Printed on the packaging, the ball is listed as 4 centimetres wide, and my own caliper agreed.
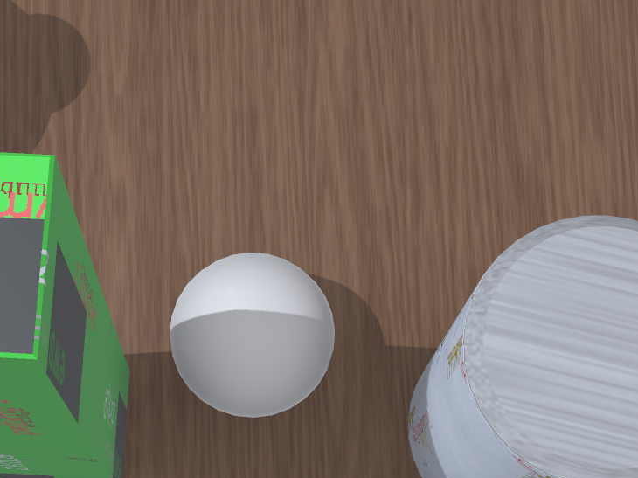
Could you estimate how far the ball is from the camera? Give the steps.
Real size ≈ 4.0 cm (given)
Endpoints: (194, 277), (310, 392)
Size in the image = √((310 − 194)² + (392 − 277)²) = 163 px
Focal length ≈ 1460 px
Depth = focal length × real size ÷ size in the image = 1460 × 4.0 ÷ 163 = 35.8 cm
